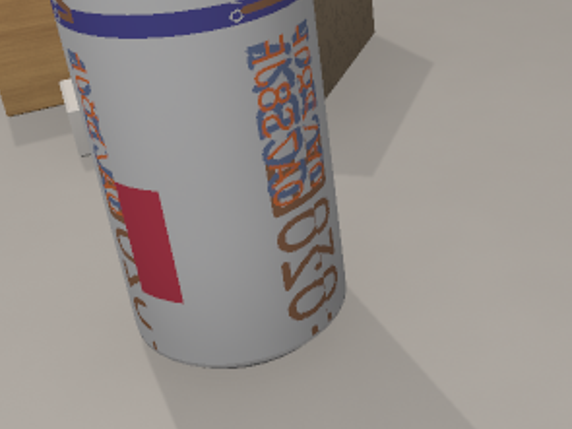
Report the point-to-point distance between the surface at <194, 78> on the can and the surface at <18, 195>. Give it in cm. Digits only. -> 14.9
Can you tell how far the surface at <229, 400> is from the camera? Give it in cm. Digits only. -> 20.9
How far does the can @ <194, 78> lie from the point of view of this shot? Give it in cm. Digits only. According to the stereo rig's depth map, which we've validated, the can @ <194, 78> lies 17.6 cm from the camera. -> 17.6
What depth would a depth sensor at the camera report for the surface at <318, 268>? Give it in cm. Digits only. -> 21.1
